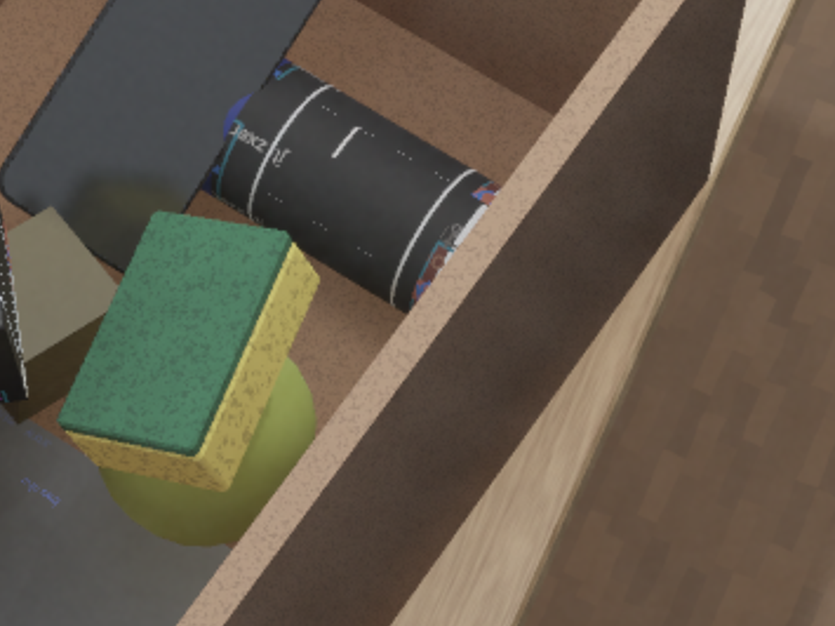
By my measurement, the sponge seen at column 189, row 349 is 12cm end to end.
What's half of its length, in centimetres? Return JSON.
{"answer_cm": 6}

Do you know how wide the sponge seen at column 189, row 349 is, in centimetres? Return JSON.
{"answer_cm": 8.3}

